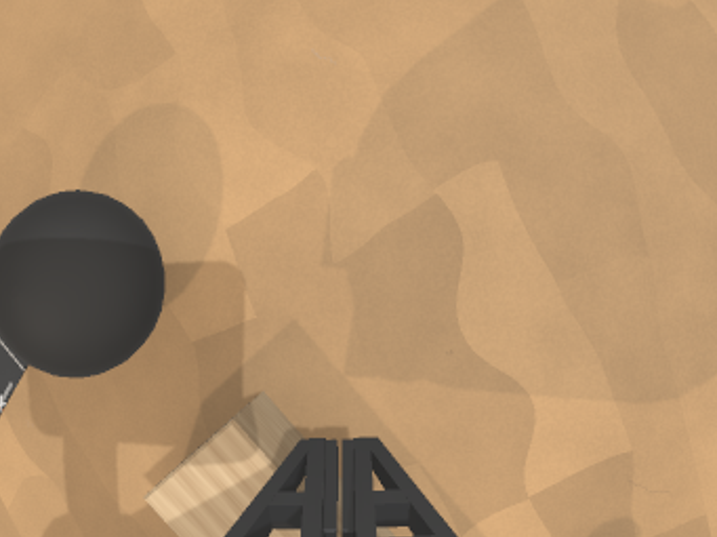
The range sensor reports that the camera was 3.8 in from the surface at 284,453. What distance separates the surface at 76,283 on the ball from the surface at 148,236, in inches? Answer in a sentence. I get 0.7 in.
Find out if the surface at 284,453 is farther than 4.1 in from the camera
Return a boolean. False
